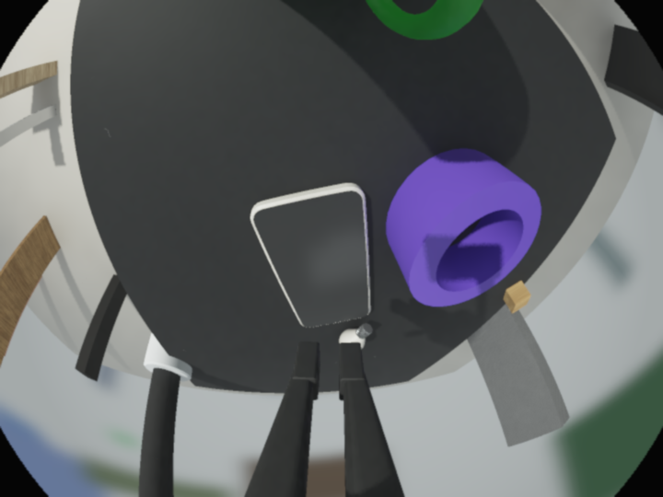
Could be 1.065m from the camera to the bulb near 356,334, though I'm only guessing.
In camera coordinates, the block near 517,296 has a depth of 0.267m.
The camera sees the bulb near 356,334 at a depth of 0.247m.
